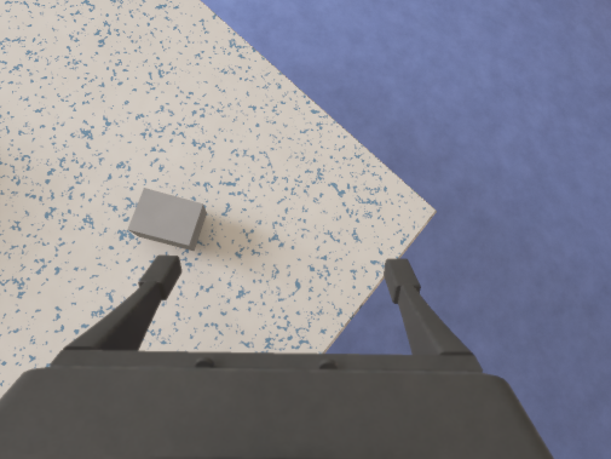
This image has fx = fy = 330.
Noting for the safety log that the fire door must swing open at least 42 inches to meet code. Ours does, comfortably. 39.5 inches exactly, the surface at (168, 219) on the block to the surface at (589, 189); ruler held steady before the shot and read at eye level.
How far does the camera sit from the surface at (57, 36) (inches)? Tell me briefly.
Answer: The depth is 7.2 inches.
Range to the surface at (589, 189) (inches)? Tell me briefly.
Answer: The camera is 31.9 inches from the surface at (589, 189).
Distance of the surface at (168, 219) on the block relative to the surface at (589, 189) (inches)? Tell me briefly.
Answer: It comes to 39.5 inches.
